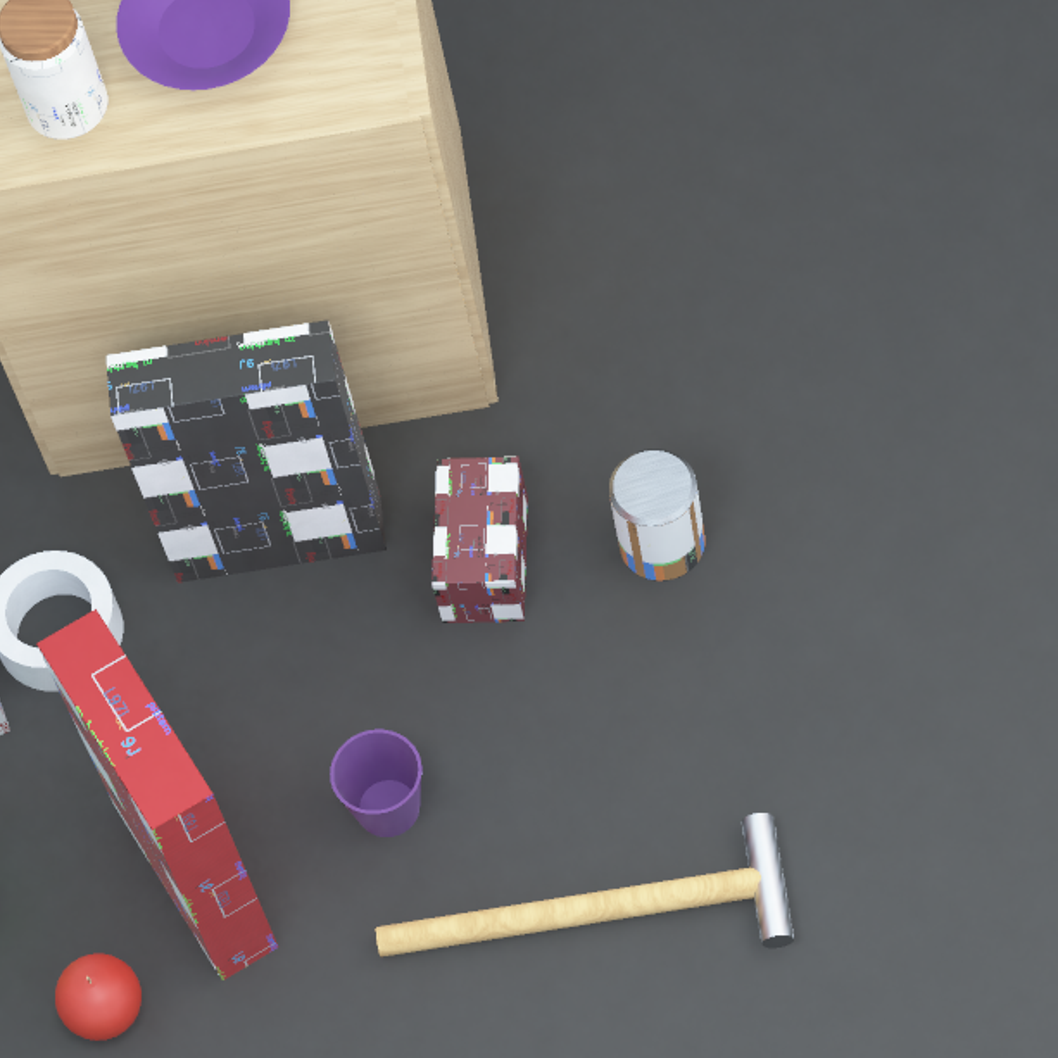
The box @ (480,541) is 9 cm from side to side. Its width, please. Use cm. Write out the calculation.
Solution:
Actual size ≈ 9.0 cm (from the question)
Answer: 9.0 cm
